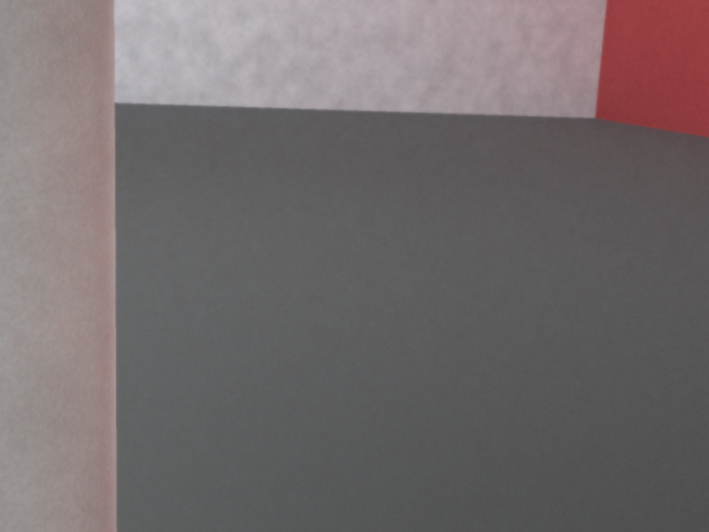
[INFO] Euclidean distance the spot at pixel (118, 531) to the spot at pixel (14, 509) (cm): 67
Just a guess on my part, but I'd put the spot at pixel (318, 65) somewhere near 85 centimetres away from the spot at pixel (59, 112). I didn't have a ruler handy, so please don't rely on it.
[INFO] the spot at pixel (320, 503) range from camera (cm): 90
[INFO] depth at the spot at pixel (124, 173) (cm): 249
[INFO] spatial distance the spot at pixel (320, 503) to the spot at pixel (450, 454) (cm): 15
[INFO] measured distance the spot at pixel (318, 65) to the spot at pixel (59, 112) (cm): 421
